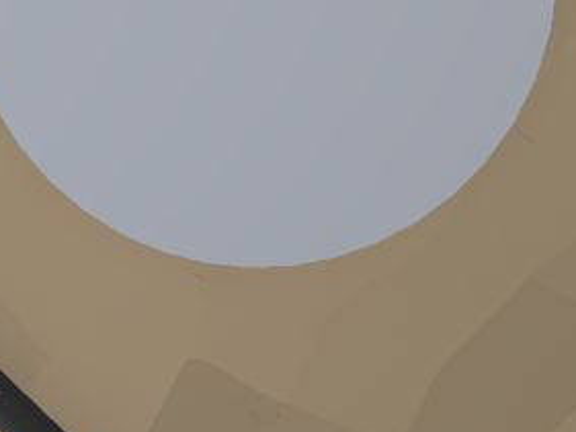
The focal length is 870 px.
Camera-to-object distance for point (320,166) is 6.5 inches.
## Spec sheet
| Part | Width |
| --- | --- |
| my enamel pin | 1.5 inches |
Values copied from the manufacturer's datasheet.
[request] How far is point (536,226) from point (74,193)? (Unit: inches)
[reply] 3.6 inches
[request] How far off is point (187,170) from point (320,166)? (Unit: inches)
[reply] 1 inch
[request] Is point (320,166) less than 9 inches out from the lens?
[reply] Yes.
